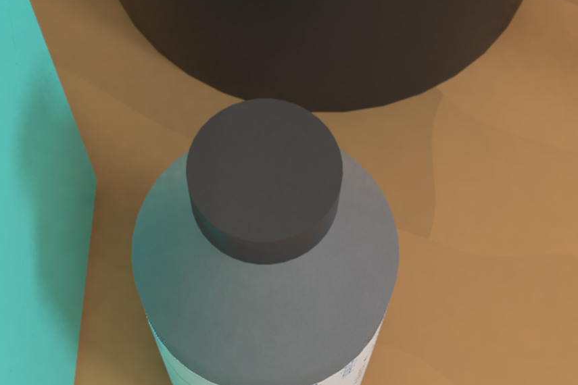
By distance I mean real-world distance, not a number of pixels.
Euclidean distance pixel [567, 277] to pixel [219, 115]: 18.2 cm
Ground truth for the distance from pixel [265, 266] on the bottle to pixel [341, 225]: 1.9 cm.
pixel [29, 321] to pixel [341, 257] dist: 9.2 cm
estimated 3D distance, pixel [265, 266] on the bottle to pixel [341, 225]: 1.9 cm
